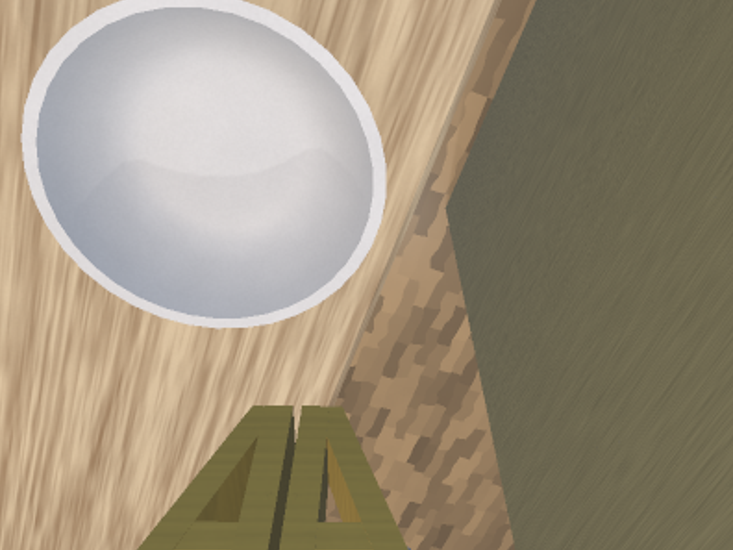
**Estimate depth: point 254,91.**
Somewhere near 165 mm.

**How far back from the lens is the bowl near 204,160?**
About 174 mm from the camera.

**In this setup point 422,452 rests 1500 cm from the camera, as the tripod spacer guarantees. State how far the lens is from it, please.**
It looks closer to 1504 mm, so I'd double-check that 1500 cm.

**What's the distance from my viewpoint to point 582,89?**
Approximately 757 mm.

